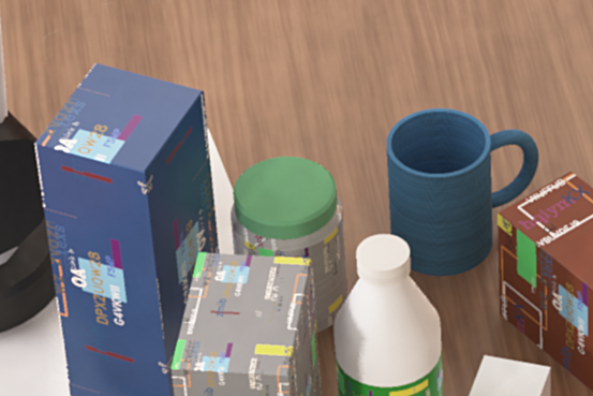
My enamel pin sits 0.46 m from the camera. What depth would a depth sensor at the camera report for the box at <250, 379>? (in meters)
1.93 m
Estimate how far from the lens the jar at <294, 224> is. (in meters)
2.12 m
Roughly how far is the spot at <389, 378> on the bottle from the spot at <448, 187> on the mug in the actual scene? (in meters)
0.22 m
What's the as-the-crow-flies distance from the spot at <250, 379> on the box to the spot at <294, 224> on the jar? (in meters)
0.21 m
